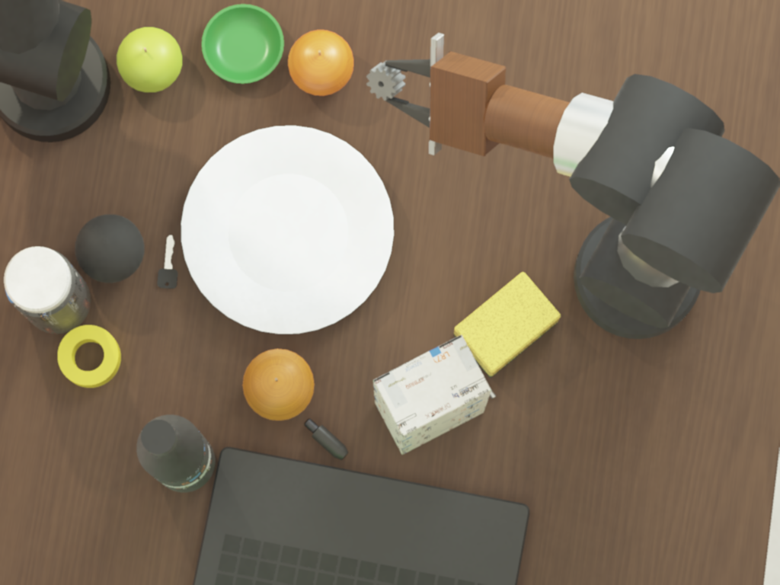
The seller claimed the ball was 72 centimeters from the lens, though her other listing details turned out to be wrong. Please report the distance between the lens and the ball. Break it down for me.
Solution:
Actual size: about 6.6 cm
Endpoints: (75, 248), (144, 248)
Size in pixels = 144 - 75 = 69 px
Focal length: about 2110 px
Depth = focal length * actual size / size in pixels = 2110 * 6.6 / 69 = 201.8 cm
